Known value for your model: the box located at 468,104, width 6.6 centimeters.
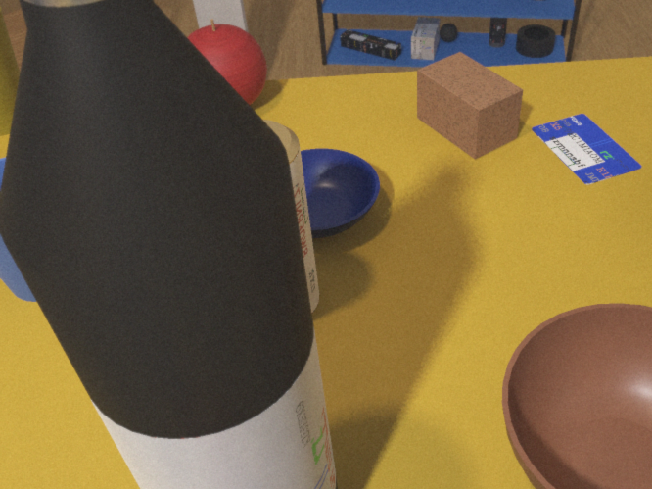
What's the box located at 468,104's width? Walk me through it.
Physical size ≈ 6.6 cm (as stated)
There's nothing to calculate: the width is 6.6 cm.
